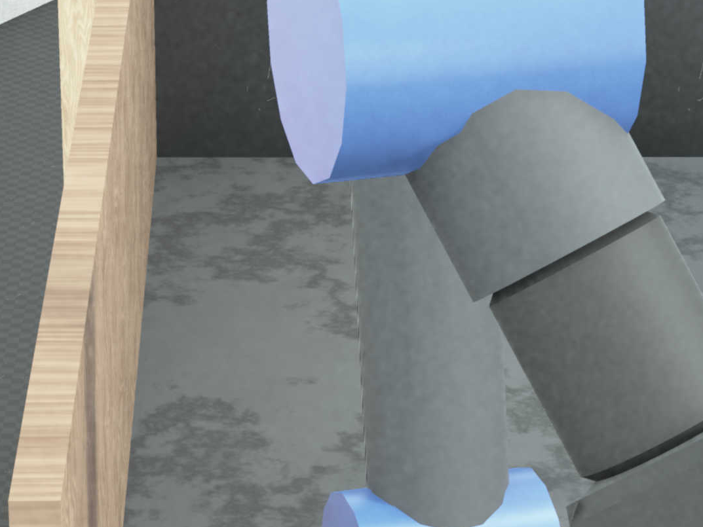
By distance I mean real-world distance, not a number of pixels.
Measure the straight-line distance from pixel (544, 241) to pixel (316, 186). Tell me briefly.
~1282 millimetres

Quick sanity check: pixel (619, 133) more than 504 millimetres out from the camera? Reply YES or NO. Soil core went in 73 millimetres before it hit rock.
YES

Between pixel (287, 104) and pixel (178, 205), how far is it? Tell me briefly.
roughly 1201 millimetres

